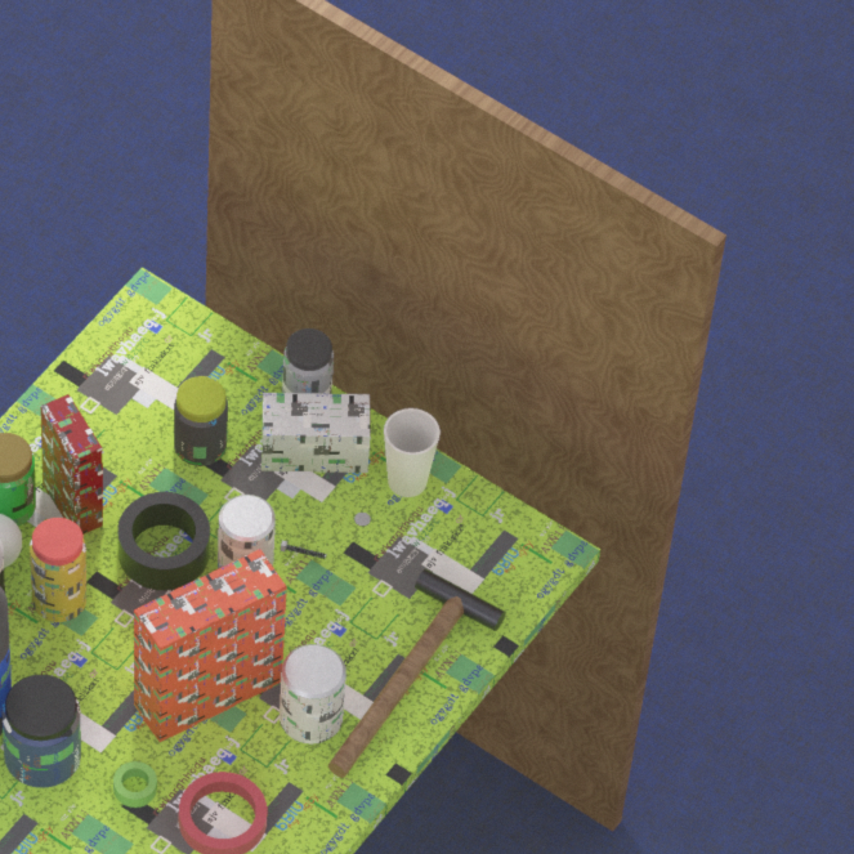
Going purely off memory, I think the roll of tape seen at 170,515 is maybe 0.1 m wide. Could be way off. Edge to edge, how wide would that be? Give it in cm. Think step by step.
Distance ≈ 554.4 cm
Opposite edges: (117, 541), (209, 541)
Span in pixels = 209 − 117 = 92 px
Focal length ≈ 4680 px
Actual span = distance × span in pixels ÷ focal length = 554.4 × 92 ÷ 4680 = 10.9 cm
